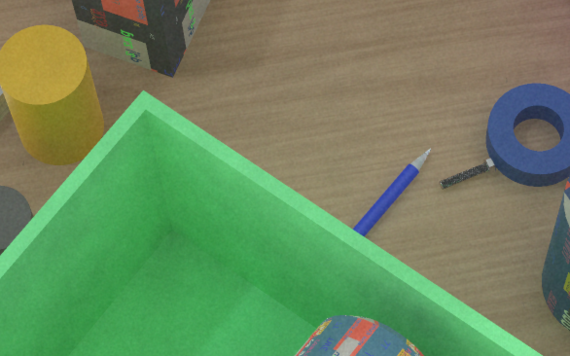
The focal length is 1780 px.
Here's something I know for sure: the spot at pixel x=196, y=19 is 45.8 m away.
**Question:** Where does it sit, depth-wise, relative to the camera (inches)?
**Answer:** It looks closer to 45.8 inches, so I'd double-check that 45.8 m.

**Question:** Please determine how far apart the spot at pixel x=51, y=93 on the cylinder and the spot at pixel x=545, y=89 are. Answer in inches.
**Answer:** 12.2 inches

